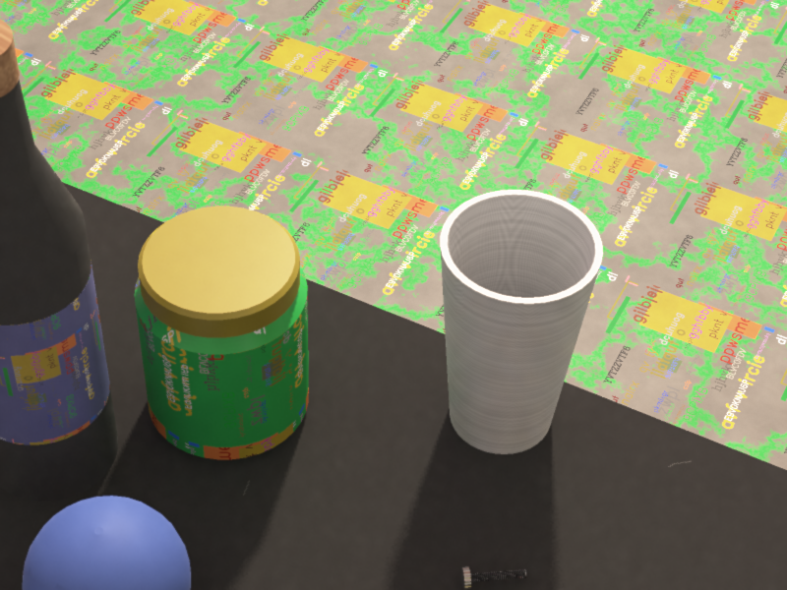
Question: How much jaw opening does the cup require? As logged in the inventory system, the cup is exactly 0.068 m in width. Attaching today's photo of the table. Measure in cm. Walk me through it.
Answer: Real size ≈ 6.8 cm (your figure)
No estimate is needed, so the answer is 6.8 cm.
